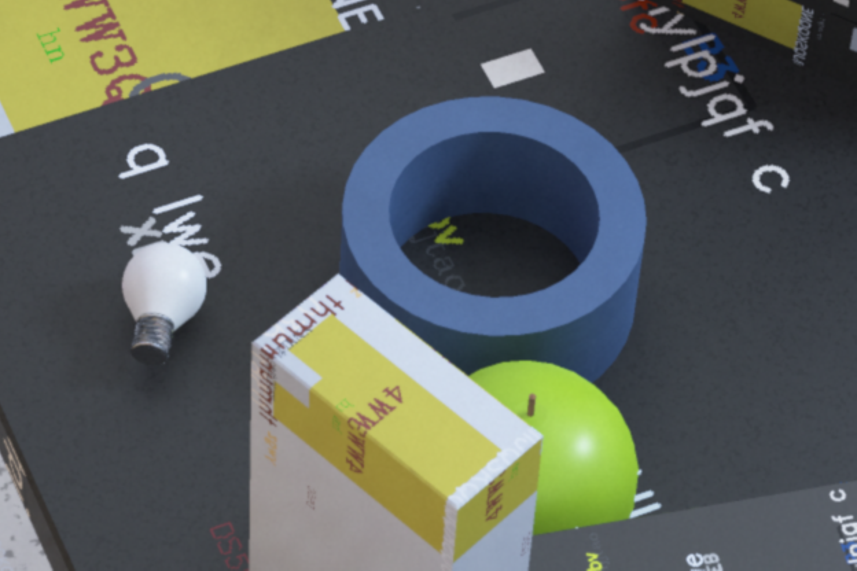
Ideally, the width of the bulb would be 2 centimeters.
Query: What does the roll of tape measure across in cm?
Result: 11
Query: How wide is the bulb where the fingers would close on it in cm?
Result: 3
